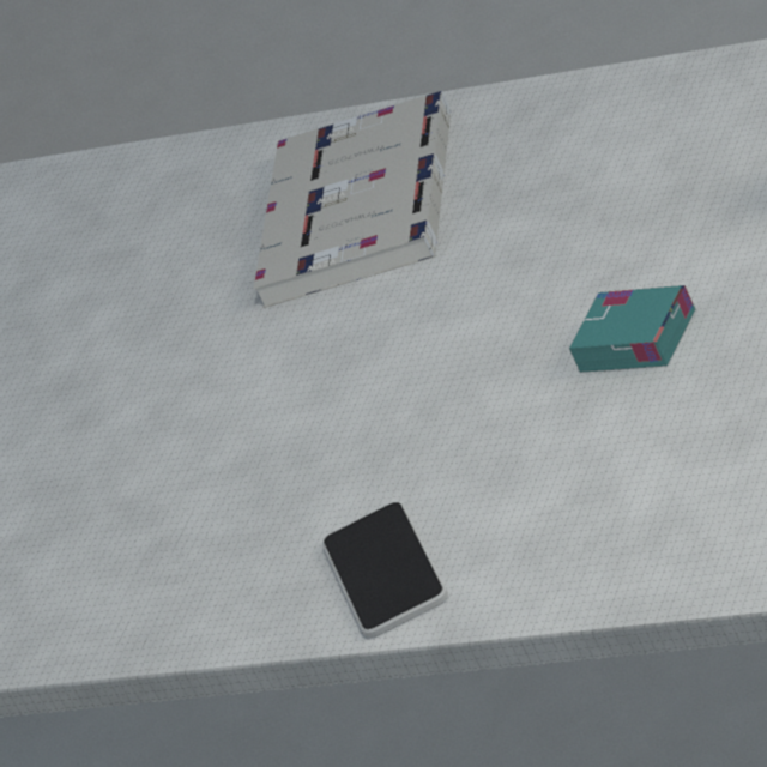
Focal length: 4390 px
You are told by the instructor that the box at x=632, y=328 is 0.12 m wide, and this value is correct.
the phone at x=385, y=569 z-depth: 4.59 m
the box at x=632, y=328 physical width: 0.12 m
